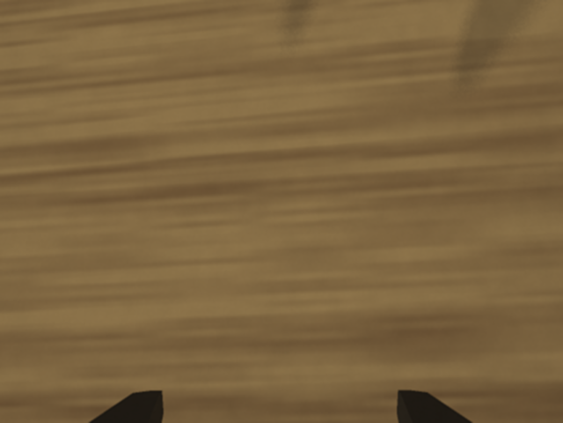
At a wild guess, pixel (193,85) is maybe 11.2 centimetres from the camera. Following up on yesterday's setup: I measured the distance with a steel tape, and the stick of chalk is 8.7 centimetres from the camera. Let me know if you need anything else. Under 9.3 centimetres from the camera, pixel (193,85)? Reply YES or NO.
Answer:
NO
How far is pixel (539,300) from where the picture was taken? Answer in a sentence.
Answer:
Pixel (539,300) sits about 11 centimetres away.
